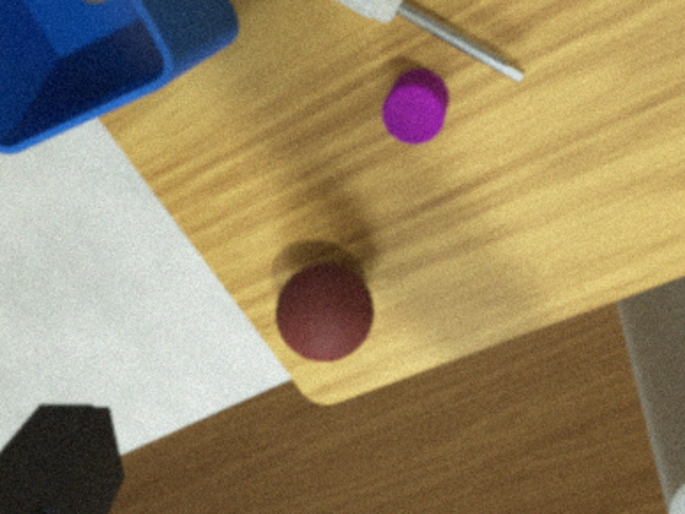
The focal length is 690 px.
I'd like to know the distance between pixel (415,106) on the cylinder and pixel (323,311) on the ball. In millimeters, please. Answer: 121 mm
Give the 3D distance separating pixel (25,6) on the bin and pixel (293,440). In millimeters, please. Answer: 1376 mm
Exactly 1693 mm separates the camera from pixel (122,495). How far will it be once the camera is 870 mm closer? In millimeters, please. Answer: 823 mm
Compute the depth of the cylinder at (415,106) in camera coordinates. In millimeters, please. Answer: 298 mm
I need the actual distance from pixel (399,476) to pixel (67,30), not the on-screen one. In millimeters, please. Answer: 1293 mm
